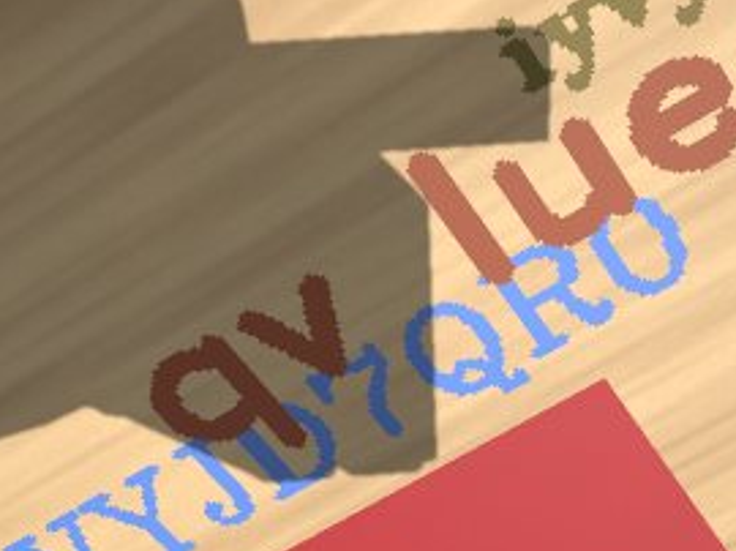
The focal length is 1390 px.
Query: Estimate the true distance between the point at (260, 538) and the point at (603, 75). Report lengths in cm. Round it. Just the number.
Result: 7
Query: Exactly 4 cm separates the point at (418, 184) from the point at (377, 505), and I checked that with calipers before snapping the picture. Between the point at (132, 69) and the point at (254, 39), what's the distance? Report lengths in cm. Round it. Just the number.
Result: 1
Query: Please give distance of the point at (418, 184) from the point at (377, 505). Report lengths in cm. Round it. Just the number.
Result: 4
